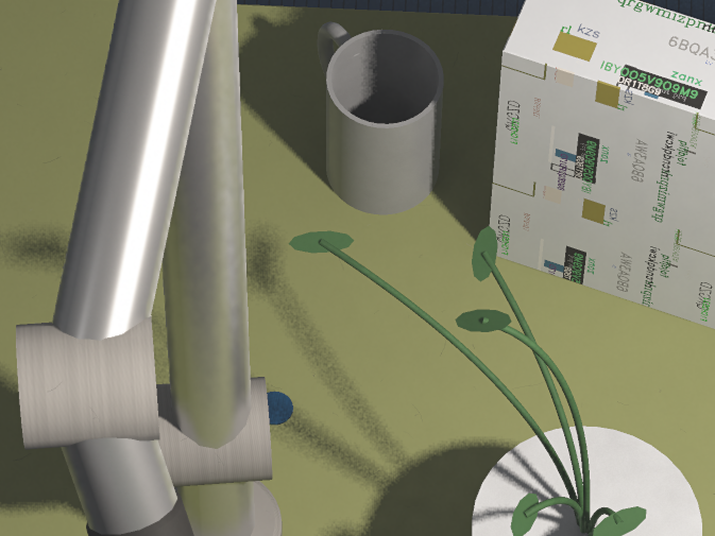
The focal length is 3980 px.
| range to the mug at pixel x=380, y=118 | 8.2 feet |
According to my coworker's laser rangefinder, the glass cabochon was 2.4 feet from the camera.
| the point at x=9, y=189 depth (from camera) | 8.1 feet |
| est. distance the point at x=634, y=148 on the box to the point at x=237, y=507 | 1 foot |
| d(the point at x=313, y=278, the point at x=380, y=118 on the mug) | 0.4 feet |
